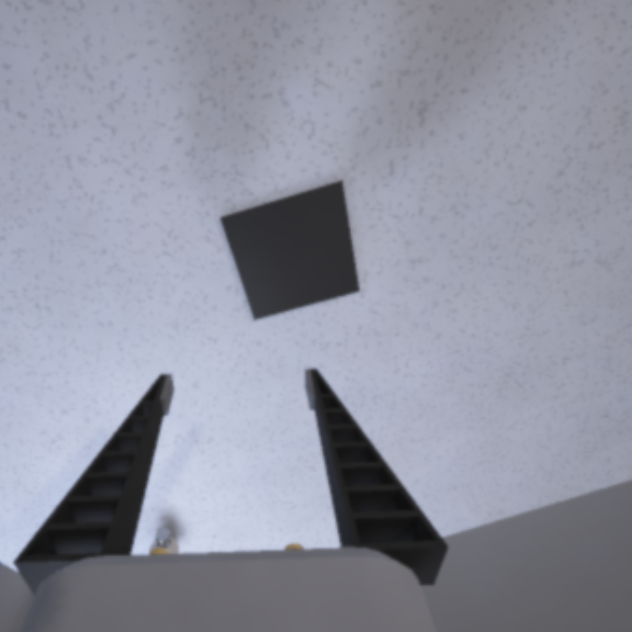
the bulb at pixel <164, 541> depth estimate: 13.1 inches
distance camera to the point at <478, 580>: 84.6 inches
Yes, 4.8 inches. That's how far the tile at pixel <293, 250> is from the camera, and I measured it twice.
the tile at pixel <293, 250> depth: 4.8 inches
